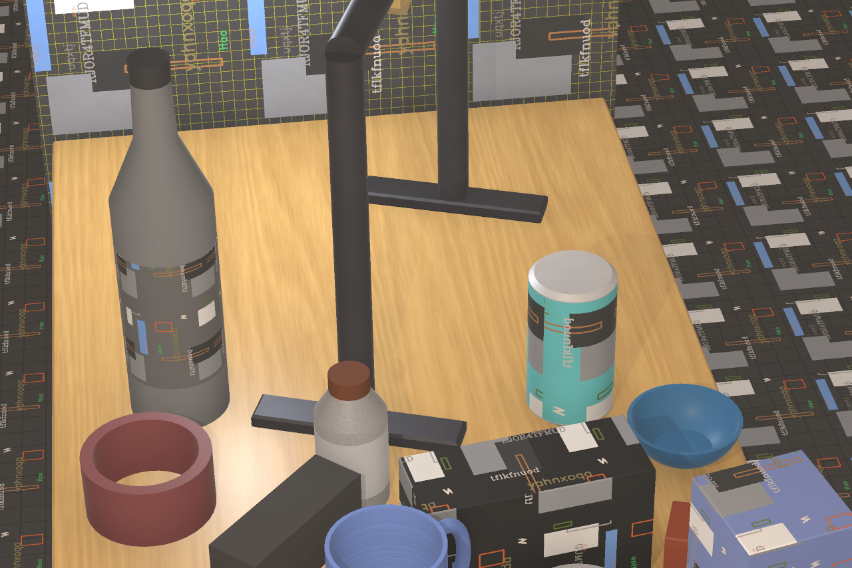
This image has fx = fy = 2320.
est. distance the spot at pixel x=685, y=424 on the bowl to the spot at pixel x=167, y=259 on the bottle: 0.41m
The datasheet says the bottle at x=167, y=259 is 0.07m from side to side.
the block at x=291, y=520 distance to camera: 1.49m
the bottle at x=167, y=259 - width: 0.07m
